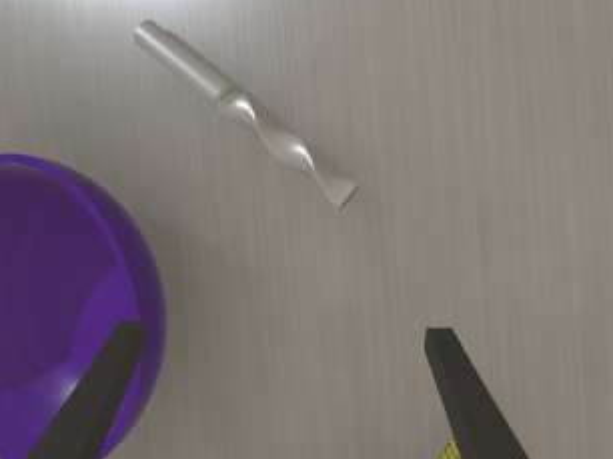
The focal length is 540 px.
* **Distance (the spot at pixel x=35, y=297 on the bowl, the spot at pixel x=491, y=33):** 18 cm
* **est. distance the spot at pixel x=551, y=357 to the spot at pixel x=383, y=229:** 5 cm
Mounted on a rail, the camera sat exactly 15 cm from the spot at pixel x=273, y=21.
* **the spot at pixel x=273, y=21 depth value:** 15 cm
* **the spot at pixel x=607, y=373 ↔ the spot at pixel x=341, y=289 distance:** 6.6 cm
